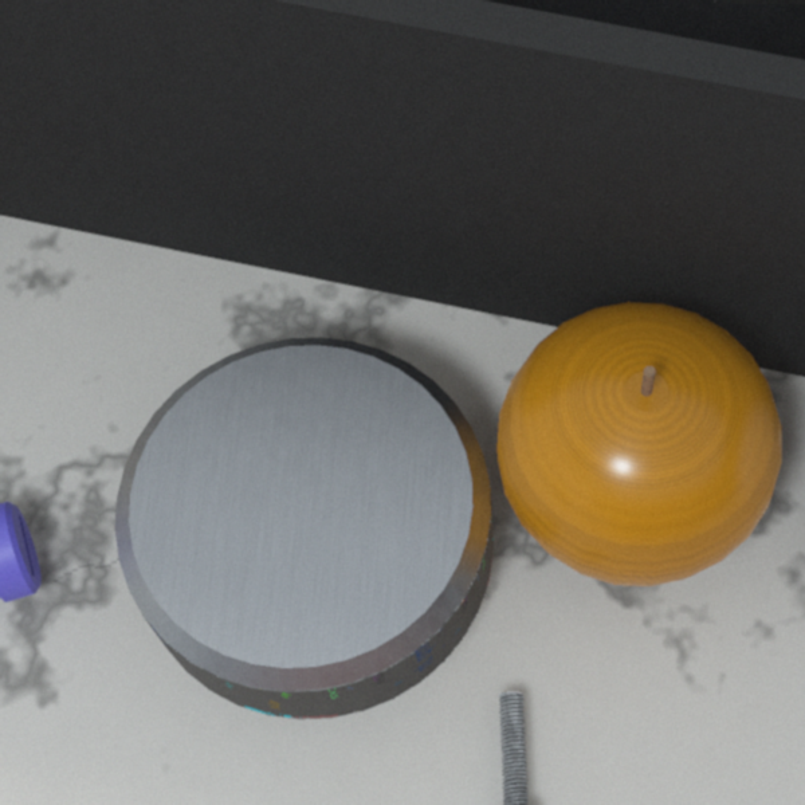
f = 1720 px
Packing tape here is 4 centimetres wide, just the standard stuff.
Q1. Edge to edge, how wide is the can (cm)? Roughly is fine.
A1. 8 centimetres

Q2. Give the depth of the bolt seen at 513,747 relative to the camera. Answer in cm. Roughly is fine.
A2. 39 centimetres

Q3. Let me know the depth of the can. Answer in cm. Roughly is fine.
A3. 38 centimetres

